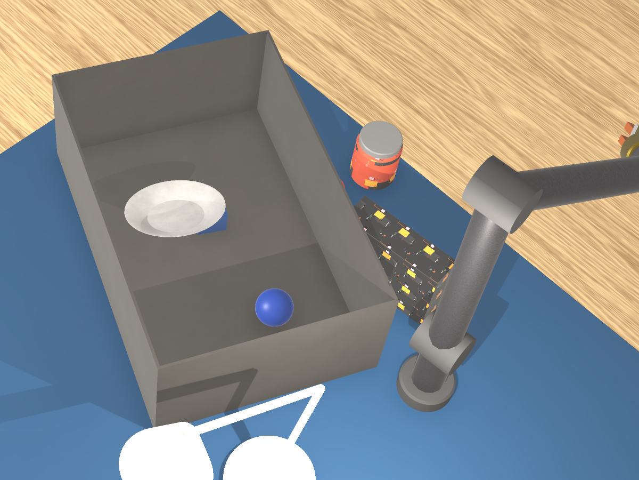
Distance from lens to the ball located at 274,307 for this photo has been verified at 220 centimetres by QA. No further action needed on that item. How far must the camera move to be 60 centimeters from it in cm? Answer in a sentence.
That comes to 160 centimeters.
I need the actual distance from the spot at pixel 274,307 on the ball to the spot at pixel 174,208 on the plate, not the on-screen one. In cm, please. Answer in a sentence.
I get 27 centimeters.
